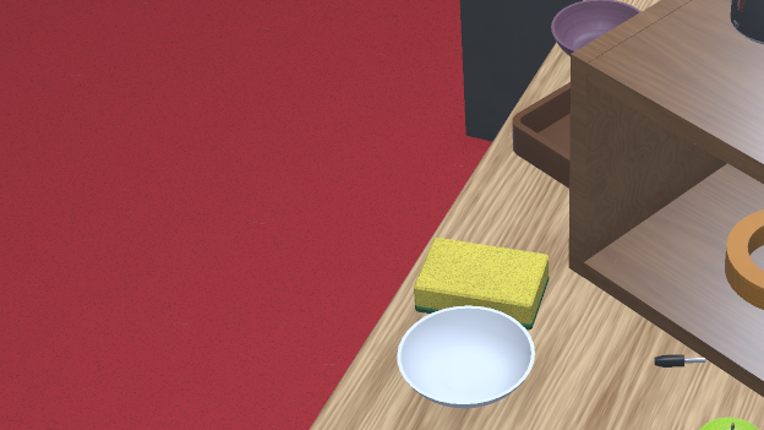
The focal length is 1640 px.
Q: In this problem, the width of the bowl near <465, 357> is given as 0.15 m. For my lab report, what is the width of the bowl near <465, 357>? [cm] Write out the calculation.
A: Real size = 15.0 cm (your figure)
No estimate is needed, so the answer is 15.0 cm.
